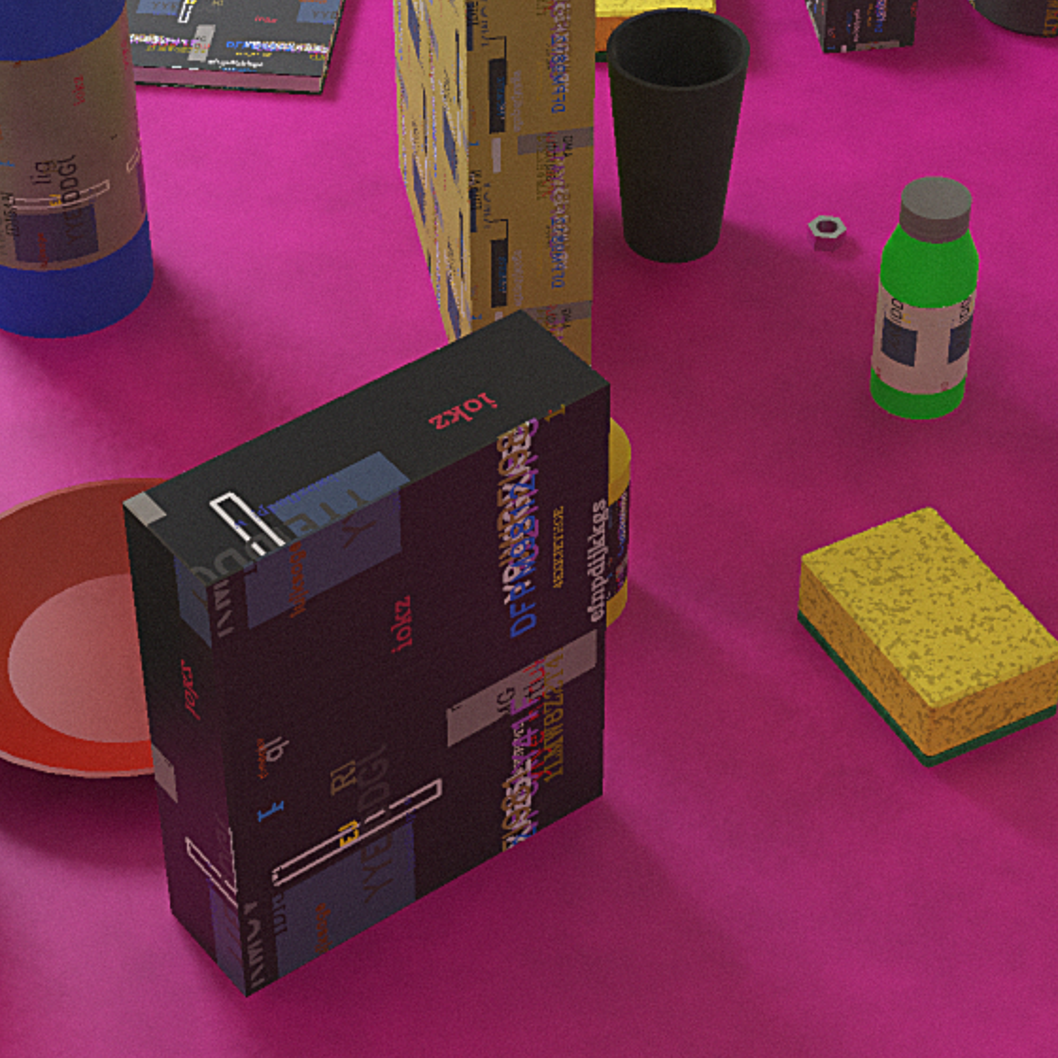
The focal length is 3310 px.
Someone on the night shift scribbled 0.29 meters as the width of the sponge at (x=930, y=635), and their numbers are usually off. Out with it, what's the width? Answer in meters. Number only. 0.07
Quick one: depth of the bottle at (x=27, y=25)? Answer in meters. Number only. 1.41
